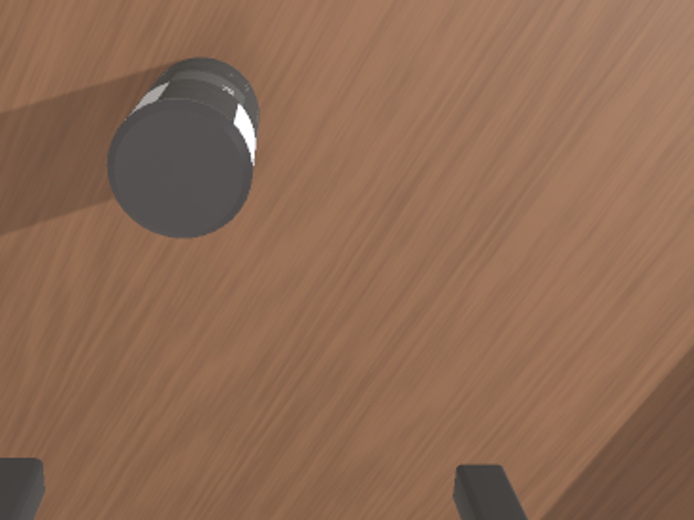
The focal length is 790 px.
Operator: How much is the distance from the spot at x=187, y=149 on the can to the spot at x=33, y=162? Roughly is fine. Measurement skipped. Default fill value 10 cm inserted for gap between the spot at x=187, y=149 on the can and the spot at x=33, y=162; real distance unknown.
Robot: A string stretched from the spot at x=187, y=149 on the can to the spot at x=33, y=162 would measure 17 cm.
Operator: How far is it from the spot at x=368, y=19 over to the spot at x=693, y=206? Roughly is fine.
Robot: The segment joining the spot at x=368, y=19 and the spot at x=693, y=206 has a length of 23 cm.
